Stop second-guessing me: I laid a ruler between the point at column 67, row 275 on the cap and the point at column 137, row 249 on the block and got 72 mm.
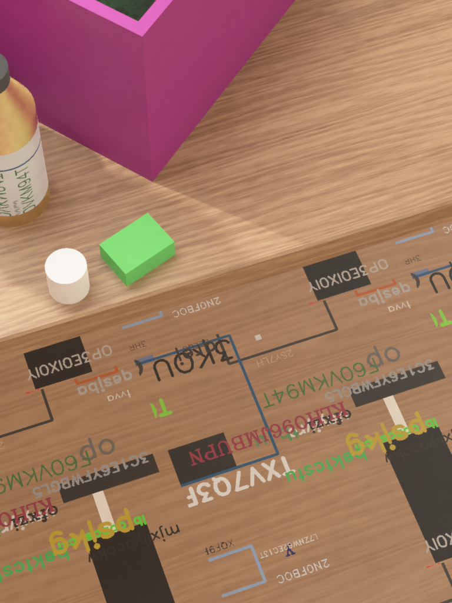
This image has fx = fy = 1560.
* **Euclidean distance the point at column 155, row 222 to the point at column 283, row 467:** 1031 mm
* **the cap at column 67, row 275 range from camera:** 1381 mm
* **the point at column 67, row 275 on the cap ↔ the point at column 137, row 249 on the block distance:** 72 mm
